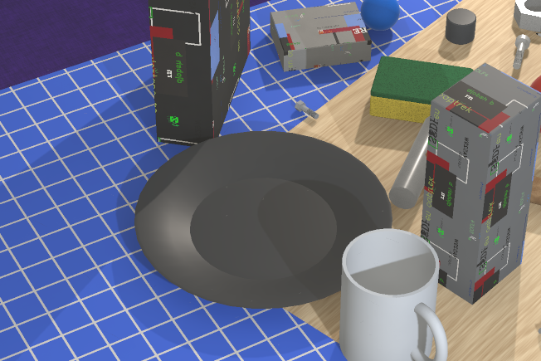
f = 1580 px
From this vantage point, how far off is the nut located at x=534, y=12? Around 5.4 feet.
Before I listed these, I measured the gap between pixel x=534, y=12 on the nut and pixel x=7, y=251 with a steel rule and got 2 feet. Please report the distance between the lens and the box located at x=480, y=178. That's 4.2 feet.
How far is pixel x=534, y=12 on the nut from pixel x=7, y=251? 2 feet
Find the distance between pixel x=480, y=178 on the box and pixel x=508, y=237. 0.3 feet
